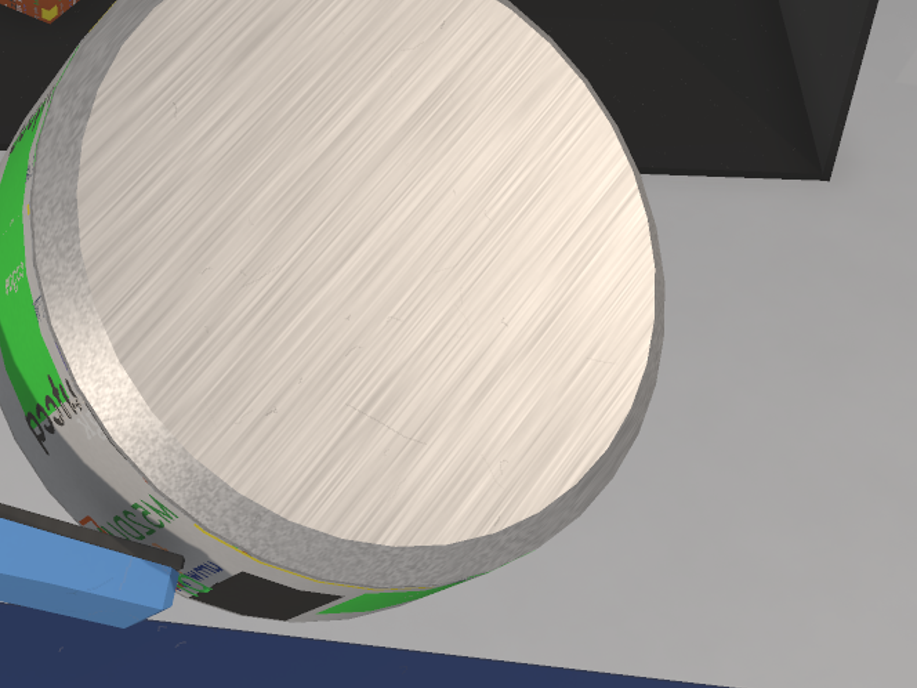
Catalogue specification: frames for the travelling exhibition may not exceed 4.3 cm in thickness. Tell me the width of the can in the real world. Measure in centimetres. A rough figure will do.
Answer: 8
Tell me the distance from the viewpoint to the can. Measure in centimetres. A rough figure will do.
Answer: 24
